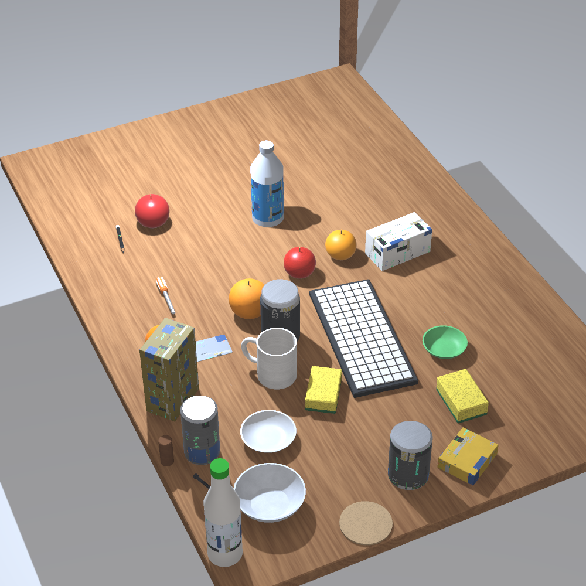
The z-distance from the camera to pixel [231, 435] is 2.5m.
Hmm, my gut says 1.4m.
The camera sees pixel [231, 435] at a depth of 2.5m.
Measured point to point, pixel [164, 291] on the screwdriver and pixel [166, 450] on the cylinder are 0.46m apart.
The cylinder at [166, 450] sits 2.42m from the camera.
